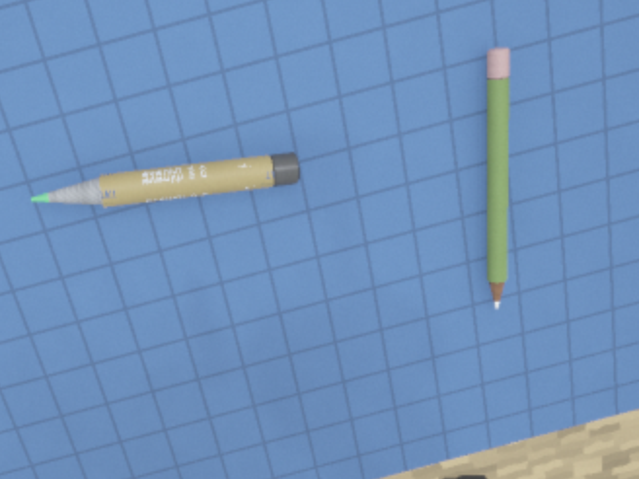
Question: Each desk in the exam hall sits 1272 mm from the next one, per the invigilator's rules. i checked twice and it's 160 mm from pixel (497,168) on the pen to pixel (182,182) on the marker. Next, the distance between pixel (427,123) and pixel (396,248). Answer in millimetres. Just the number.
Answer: 67

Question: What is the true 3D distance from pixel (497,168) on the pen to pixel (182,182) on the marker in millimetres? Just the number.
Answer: 160

